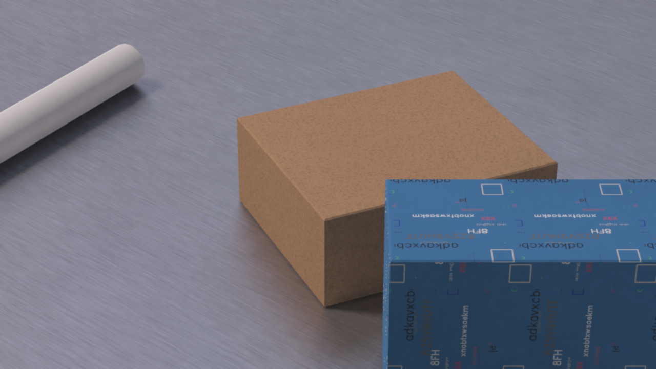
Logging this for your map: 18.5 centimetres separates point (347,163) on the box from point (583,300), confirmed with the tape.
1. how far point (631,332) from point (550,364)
3.8 centimetres
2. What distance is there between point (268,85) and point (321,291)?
I get 23.5 centimetres.
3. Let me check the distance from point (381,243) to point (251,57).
It comes to 27.4 centimetres.
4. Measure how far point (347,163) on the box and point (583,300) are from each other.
The answer is 18.5 centimetres.
